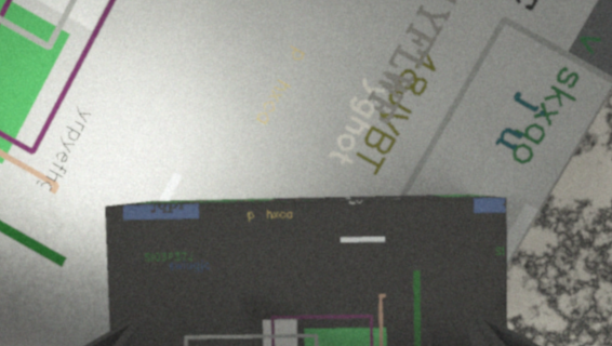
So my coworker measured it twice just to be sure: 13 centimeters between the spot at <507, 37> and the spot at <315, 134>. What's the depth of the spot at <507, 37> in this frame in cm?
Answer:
It's 29.9 centimeters away.
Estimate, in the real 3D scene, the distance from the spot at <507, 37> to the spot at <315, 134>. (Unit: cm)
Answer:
13 centimeters
